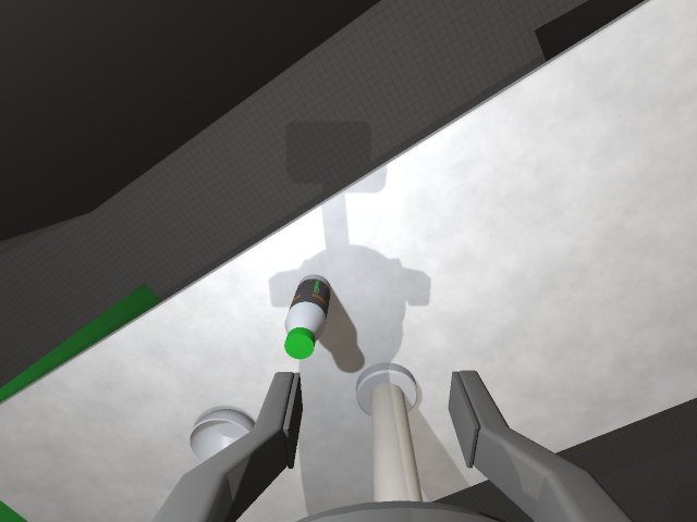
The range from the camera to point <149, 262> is 1260 mm.
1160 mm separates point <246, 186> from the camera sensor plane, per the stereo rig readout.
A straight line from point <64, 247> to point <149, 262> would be 290 mm long.
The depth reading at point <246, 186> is 1160 mm.
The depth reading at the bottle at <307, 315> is 390 mm.
